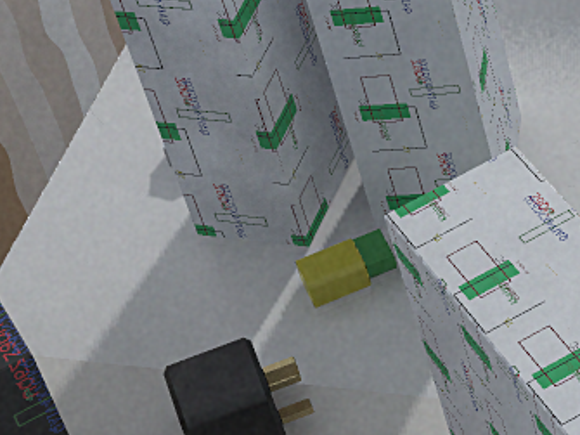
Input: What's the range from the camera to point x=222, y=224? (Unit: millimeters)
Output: It's 1325 mm away.
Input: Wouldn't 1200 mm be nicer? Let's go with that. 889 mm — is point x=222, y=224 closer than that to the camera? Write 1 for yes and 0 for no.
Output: 0
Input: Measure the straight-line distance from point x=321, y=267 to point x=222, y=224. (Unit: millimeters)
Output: Roughly 71 mm in a straight line.
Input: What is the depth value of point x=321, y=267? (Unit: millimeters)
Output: That's 1276 mm.
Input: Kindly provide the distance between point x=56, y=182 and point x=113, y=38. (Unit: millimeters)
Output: My estimate is 809 mm.
